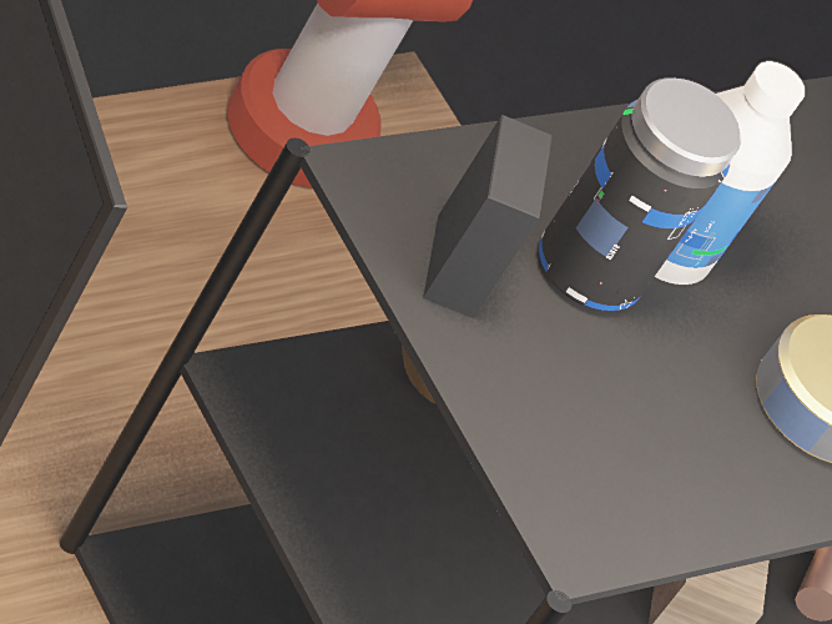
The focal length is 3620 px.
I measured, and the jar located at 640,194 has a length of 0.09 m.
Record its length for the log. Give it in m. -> 0.09 m
